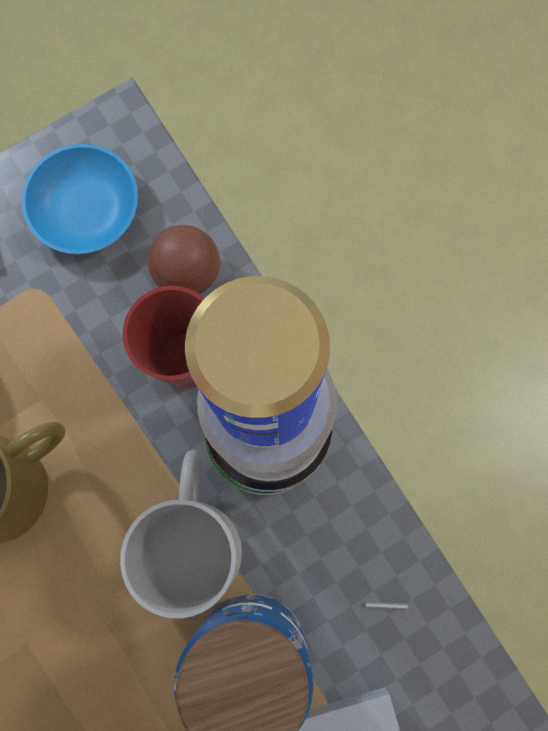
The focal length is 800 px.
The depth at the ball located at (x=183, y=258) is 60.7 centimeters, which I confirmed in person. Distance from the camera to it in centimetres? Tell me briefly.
It's 60.7 centimeters, as stated.
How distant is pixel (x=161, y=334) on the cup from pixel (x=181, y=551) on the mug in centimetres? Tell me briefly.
I get 16.9 centimeters.
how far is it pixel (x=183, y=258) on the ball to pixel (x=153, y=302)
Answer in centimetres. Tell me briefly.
5.4 centimeters
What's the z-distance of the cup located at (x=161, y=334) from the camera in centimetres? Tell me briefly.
The camera is 62.6 centimeters from the cup located at (x=161, y=334).
